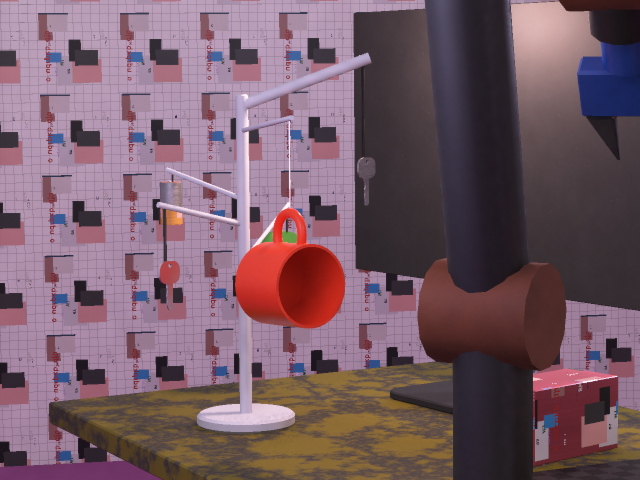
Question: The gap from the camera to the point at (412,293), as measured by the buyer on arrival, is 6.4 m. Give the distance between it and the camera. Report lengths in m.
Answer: 6.4 m

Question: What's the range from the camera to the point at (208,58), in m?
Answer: 6.18 m

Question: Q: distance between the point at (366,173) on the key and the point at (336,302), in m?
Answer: 0.26 m

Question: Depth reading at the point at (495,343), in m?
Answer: 1.73 m

